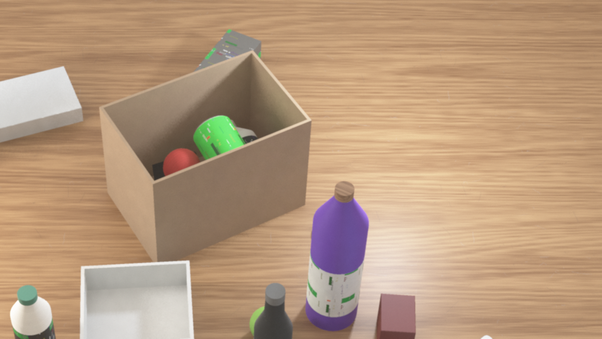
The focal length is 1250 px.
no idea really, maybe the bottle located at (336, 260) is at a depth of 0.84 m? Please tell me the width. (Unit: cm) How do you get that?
Depth ≈ 198.8 cm
Opposite edges: (310, 253), (364, 258)
Apparent size = √((364 - 310)² + (258 - 253)²) = 54 px
Real size = depth × apparent size / focal length = 198.8 × 54 / 1250 = 8.6 cm
